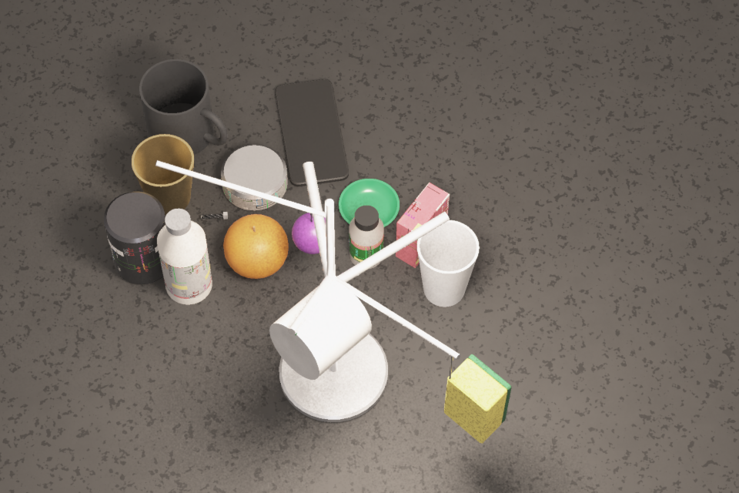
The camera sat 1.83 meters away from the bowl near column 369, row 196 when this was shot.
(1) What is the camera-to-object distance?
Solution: 1.83 meters.
